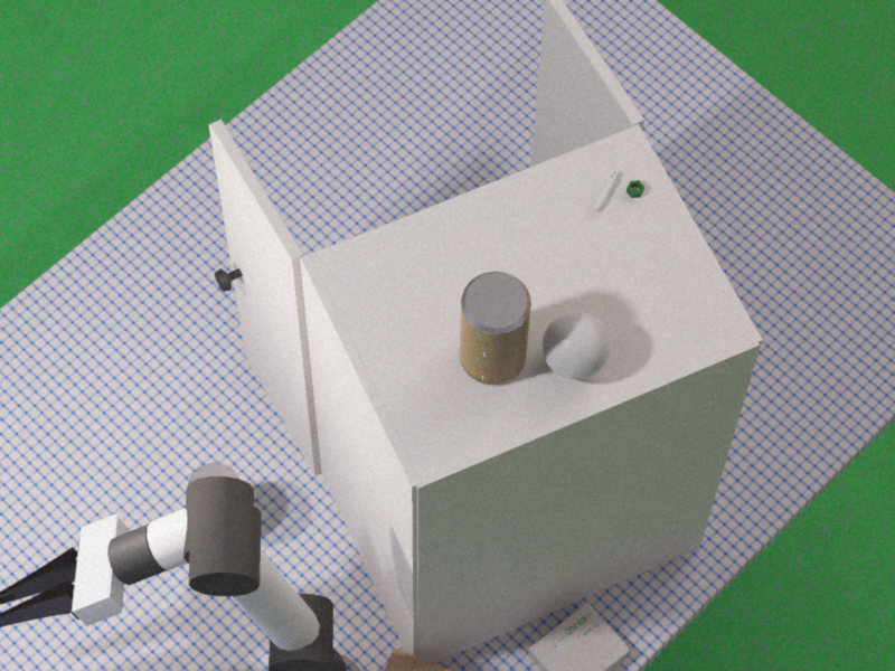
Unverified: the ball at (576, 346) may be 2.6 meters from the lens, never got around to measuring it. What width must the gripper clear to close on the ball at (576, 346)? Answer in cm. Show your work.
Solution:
Distance from the camera ≈ 223.6 cm
Edges: (552, 322), (600, 369)
Apparent span = √((600 − 552)² + (369 − 322)²) = 67 px
Focal length ≈ 2320 px
Actual span = distance from the camera × apparent span / focal length = 223.6 × 67 / 2320 = 6.5 cm
